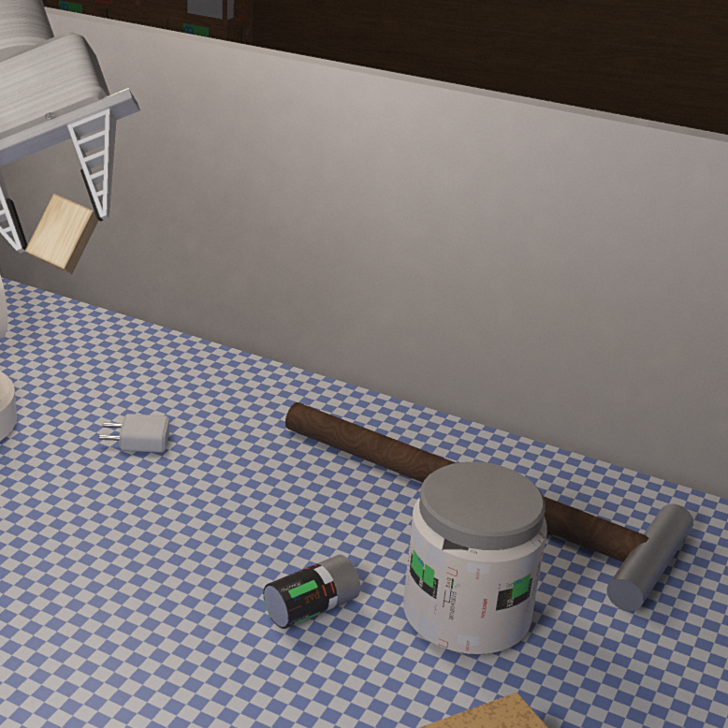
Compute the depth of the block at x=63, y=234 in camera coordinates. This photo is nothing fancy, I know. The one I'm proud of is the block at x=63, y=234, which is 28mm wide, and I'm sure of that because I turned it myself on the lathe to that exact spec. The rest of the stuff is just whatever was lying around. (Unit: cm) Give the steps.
Physical size = 2.8 cm, as given
Endpoints: (39, 222), (85, 244)
Size in pixels = √((85 - 39)² + (244 - 222)²) = 51 px
Focal length ≈ 1250 px
Distance from the camera = focal length · physical size / size in pixels = 1250 · 2.8 / 51 = 68.6 cm
